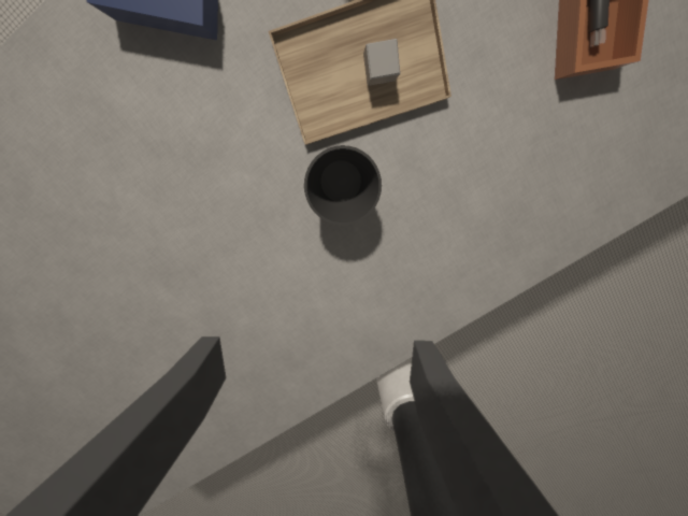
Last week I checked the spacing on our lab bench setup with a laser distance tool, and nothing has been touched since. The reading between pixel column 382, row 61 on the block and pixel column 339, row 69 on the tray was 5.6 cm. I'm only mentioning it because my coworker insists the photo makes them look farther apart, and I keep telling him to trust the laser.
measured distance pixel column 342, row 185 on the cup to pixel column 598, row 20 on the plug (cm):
33.5
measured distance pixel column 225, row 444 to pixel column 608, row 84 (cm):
78.2
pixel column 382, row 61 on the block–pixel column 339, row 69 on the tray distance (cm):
5.6
